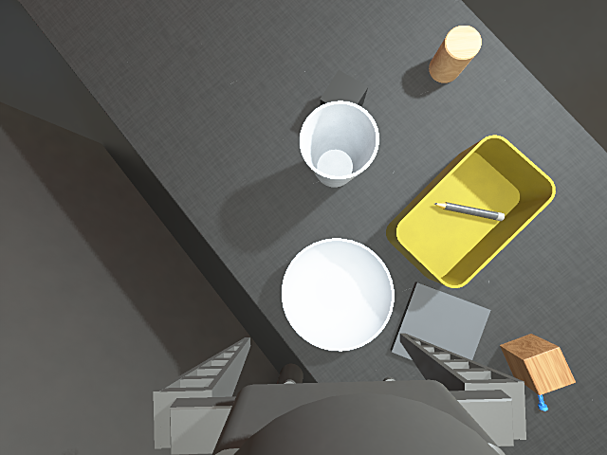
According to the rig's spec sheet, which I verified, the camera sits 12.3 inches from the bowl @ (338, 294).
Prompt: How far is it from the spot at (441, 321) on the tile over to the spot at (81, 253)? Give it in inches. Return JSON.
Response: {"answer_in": 25.1}

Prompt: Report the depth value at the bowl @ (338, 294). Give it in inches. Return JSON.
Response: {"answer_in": 12.3}

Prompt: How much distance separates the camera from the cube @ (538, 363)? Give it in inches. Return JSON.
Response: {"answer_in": 10.3}

